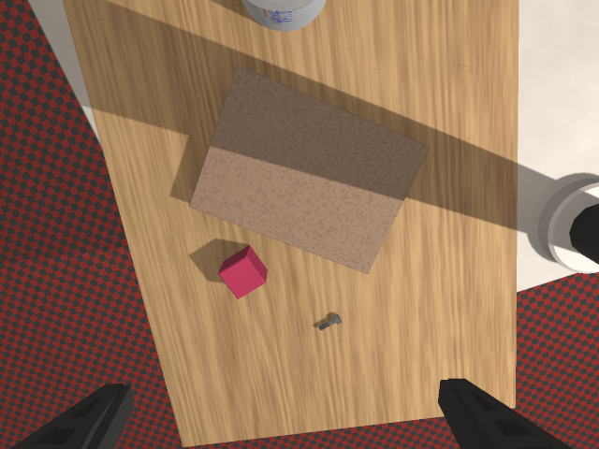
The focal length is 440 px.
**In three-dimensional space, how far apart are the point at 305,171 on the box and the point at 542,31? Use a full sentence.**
The distance from the point at 305,171 on the box to the point at 542,31 is 23.5 cm.

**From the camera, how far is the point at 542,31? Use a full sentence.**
The point at 542,31 has a depth from the camera of 37.6 cm.

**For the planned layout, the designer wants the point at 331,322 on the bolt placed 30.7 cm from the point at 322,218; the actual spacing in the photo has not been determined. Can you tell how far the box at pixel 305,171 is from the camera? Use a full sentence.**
The distance from the camera to the box at pixel 305,171 is 38.9 cm.

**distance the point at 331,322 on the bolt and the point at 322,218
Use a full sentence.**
Measured in 3D, the distance from the point at 331,322 on the bolt to the point at 322,218 is 11.6 cm.

